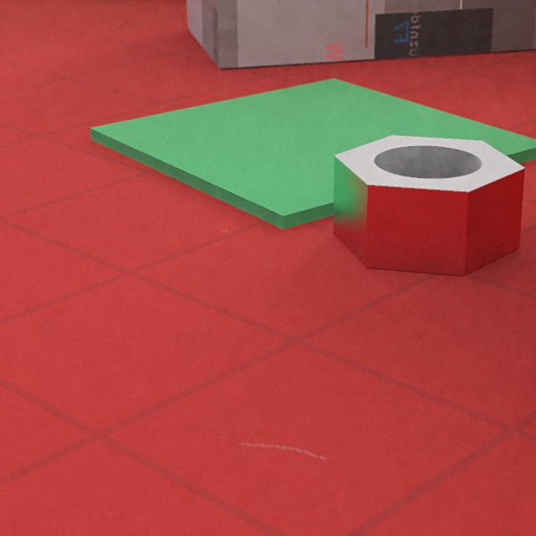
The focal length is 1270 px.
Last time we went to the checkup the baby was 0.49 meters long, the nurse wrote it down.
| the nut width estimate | 0.03 meters |
